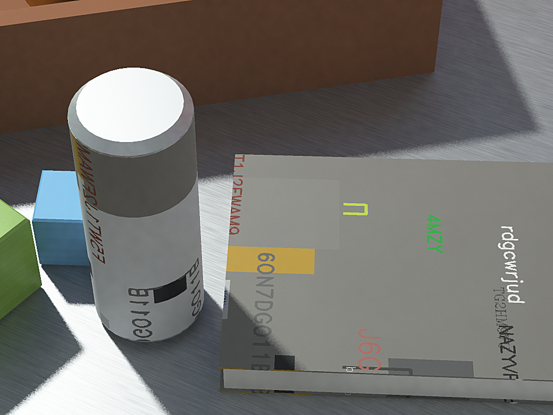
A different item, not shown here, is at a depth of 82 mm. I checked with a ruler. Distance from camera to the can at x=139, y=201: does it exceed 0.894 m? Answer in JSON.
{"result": false}
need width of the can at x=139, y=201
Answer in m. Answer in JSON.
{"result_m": 0.051}
